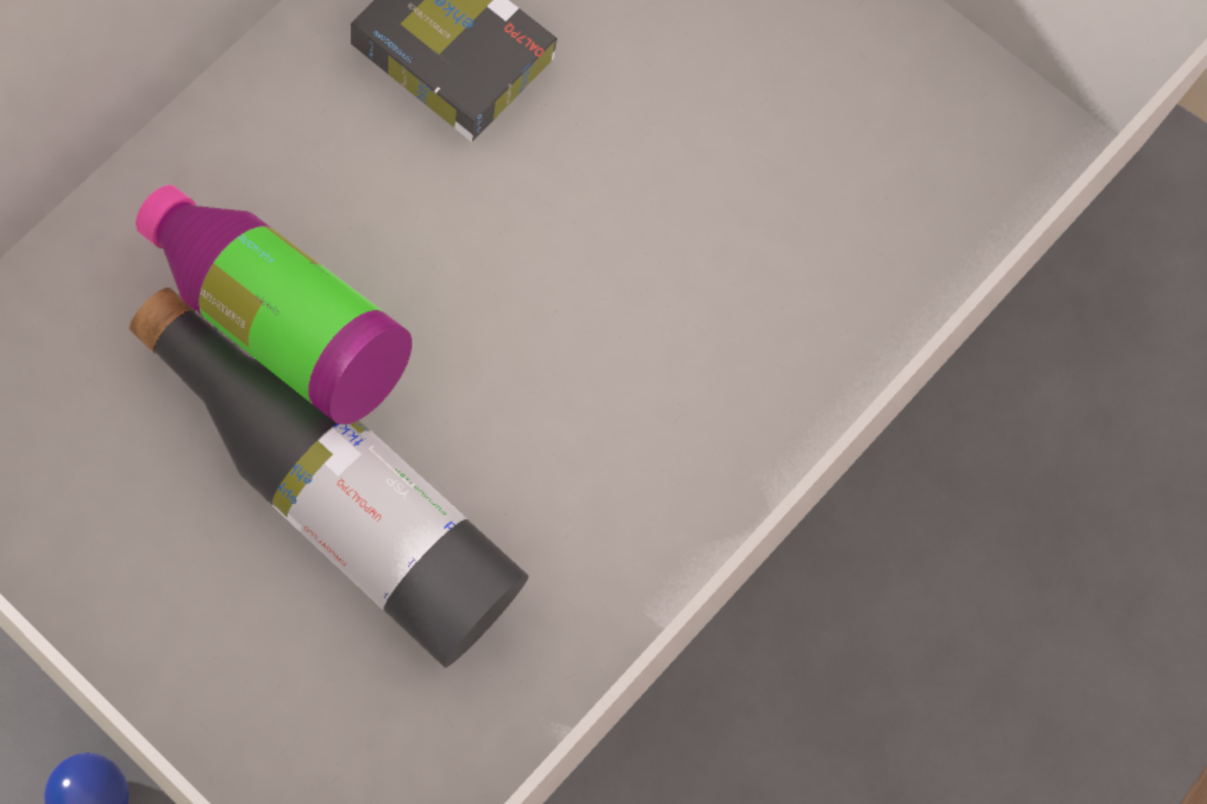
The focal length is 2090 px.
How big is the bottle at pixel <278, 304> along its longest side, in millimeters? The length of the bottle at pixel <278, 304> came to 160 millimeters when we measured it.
160 millimeters, as you mentioned.
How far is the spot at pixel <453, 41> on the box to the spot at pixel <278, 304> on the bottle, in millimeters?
208 millimeters
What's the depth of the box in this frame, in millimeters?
1119 millimeters from the camera.
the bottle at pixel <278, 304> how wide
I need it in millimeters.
55 millimeters wide.
